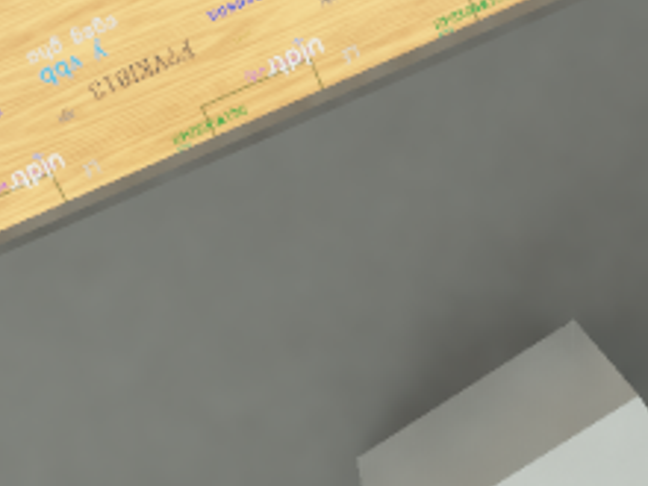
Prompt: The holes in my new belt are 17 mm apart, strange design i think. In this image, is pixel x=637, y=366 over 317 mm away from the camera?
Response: no

